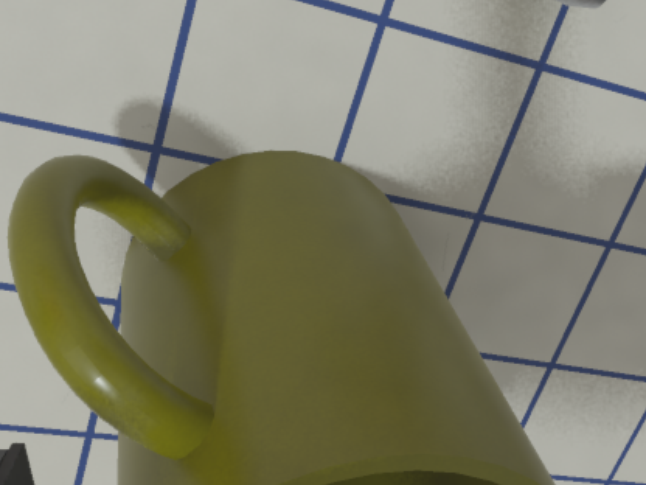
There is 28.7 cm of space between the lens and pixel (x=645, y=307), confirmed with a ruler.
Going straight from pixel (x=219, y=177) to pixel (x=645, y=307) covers 15.3 cm.
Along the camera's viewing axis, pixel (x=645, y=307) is 28.7 cm out.
